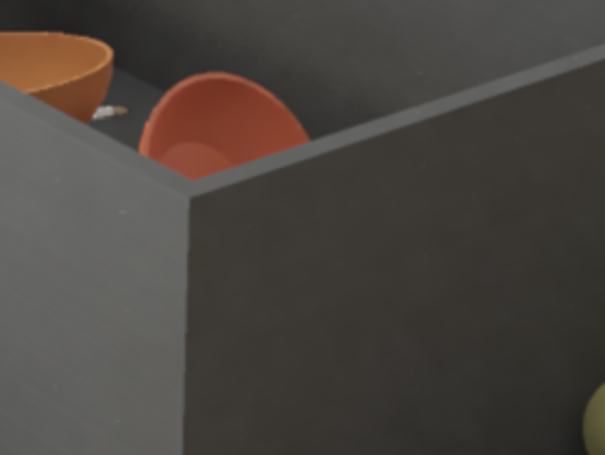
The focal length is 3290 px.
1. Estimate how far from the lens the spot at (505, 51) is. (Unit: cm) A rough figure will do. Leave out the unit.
180
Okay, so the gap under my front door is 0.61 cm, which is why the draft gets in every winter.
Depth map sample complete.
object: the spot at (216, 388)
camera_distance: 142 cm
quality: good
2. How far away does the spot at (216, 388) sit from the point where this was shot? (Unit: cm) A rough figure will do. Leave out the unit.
142
